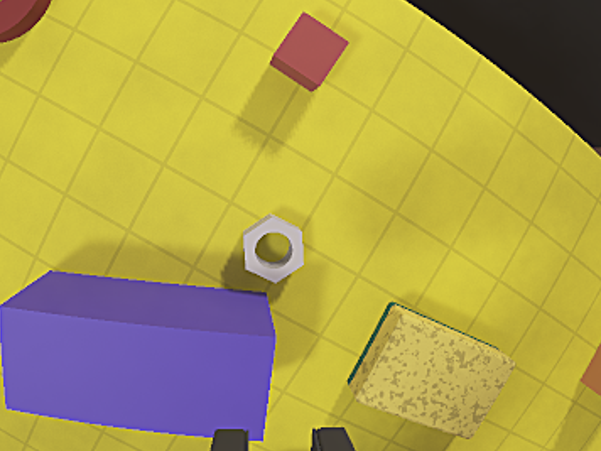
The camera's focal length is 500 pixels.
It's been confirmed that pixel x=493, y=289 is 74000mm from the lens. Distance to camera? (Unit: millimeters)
It looks closer to 315mm, so I'd double-check that 74000mm.
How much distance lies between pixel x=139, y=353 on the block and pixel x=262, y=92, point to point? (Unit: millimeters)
157mm.
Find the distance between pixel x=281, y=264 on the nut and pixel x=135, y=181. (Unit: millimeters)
96mm.
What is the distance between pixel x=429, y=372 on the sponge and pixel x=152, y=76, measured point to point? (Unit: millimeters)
237mm.
